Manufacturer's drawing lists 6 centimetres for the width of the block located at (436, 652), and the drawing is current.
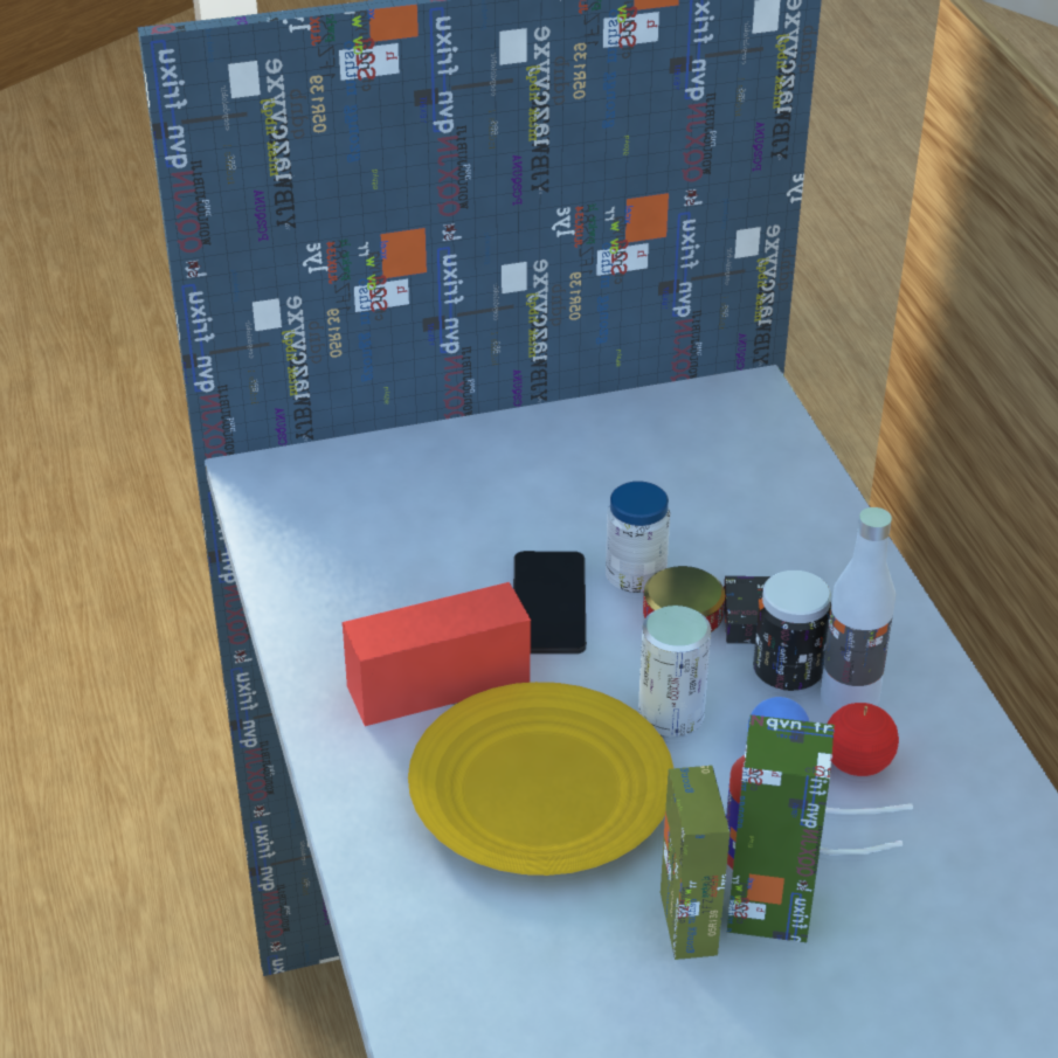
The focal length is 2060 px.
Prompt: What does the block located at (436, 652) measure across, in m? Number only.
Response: 0.06

